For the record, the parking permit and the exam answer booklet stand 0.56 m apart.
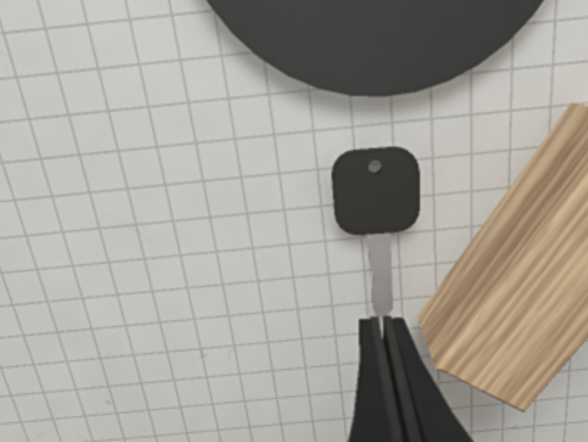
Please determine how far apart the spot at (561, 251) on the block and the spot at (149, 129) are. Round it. 0.11 m
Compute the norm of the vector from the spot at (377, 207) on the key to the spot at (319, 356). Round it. 0.05 m
